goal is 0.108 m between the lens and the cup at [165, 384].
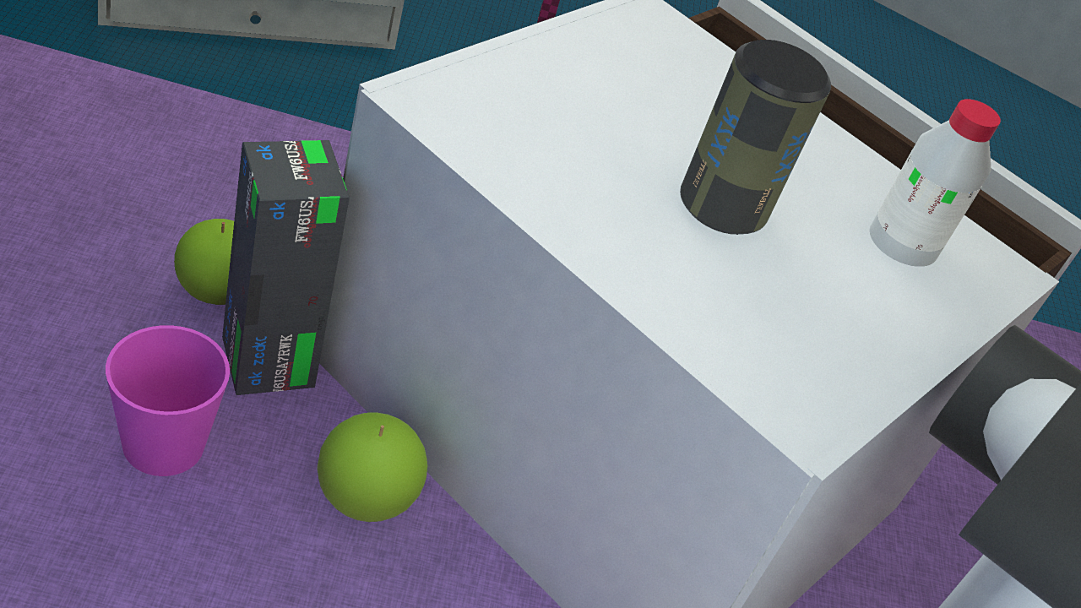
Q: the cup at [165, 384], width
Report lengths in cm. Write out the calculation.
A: Distance ≈ 93.9 cm
Opposite edges: (114, 411), (226, 386)
Apparent size = √((226 - 114)² + (411 - 386)²) = 115 px
Focal length ≈ 1280 px
True size = distance × apparent size / focal length = 93.9 × 115 / 1280 = 8.4 cm
